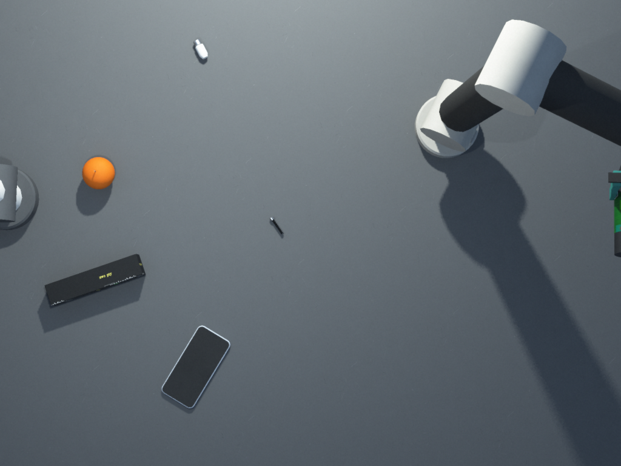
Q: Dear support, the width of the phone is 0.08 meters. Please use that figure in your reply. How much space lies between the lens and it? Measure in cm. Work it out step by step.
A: Actual size = 8.0 cm (given)
Opposite edges: (180, 357), (212, 376)
Apparent size = sqrt((212 - 180)^2 + (376 - 357)^2) = 37 px
Focal length: about 1030 px
Depth = focal length * actual size / apparent size = 1030 * 8.0 / 37 = 222.7 cm
